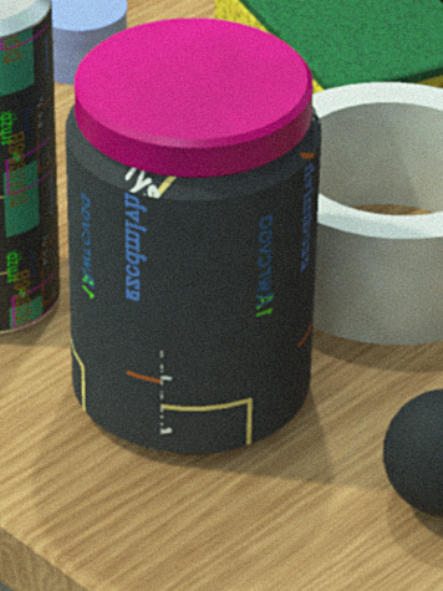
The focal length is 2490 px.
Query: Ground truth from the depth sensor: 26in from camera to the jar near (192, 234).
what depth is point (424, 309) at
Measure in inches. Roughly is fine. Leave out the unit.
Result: 29
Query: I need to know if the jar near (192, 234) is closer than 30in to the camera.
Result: yes
